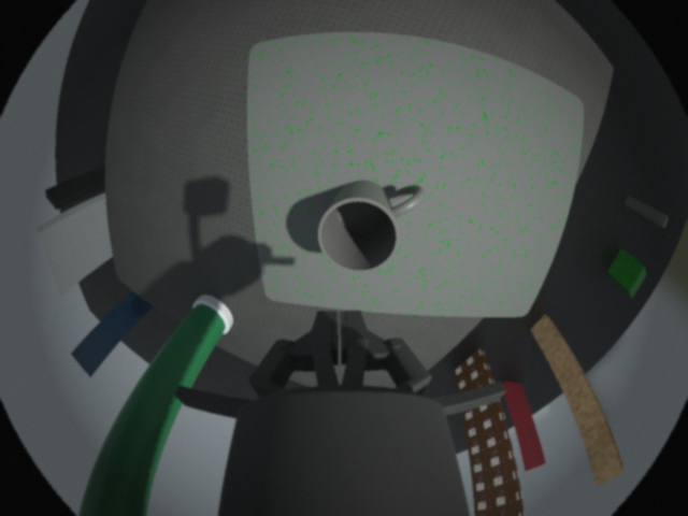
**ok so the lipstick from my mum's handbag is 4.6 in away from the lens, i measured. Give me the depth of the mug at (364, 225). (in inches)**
11.4

